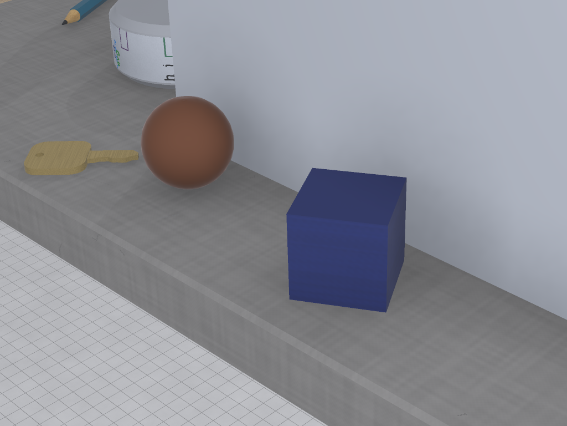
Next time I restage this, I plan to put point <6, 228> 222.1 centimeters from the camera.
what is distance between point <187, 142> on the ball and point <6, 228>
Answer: 193.7 centimeters
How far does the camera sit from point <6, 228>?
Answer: 228.6 centimeters
